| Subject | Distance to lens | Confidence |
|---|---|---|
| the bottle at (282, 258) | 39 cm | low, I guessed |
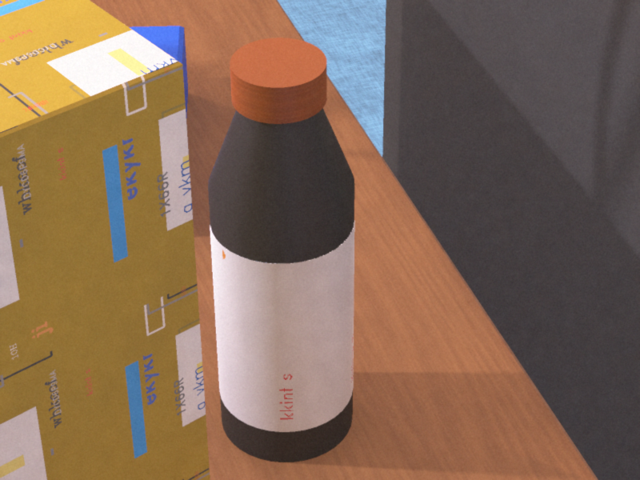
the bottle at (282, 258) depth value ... 51.2 cm.
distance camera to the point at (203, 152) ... 72.4 cm.
